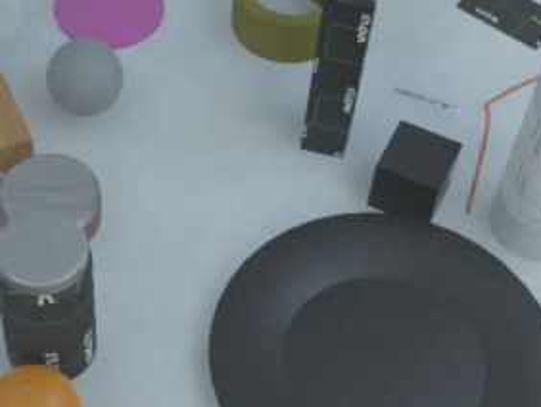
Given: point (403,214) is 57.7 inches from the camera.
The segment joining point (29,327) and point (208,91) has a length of 18 inches.
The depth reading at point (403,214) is 57.7 inches.
